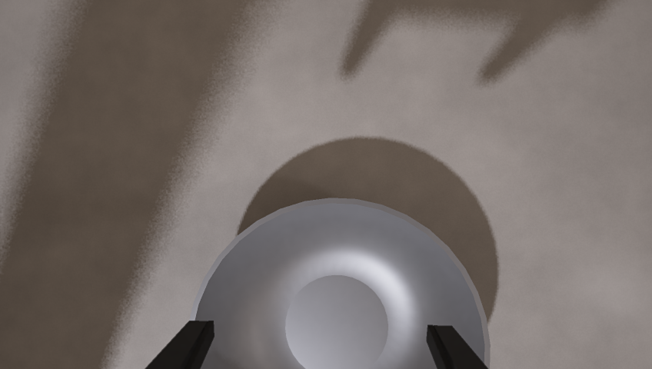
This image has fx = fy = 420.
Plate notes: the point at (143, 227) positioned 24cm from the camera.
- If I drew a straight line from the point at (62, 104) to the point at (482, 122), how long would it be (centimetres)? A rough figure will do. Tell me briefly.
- 24cm
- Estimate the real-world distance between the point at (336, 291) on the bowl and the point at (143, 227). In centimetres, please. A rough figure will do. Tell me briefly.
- Straight line: 12cm.
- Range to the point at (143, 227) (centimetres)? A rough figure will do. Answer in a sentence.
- That's 24cm.
